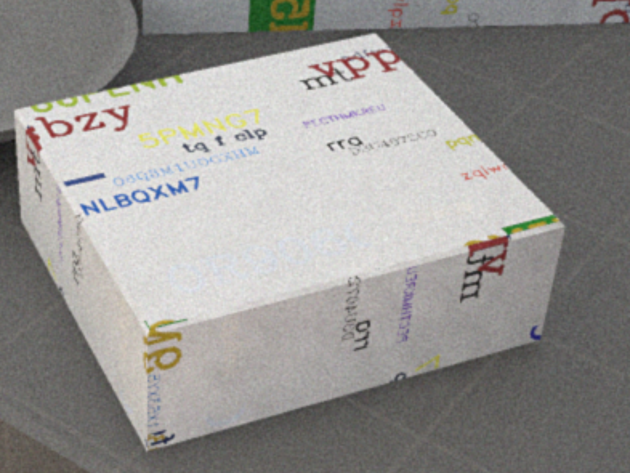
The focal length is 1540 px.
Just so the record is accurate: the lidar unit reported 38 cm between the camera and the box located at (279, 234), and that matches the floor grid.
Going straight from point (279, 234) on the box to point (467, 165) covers 5.8 cm.
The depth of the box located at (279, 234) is 38 cm.
